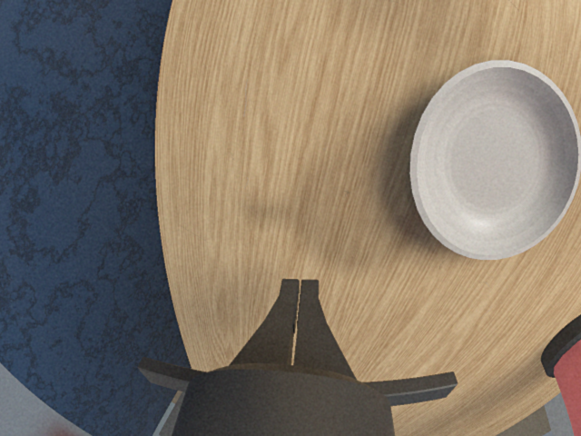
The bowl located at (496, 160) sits 97 millimetres from the camera.
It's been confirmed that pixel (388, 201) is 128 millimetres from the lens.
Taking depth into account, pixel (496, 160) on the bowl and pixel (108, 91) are 543 millimetres apart.
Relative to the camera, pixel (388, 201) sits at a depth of 128 millimetres.
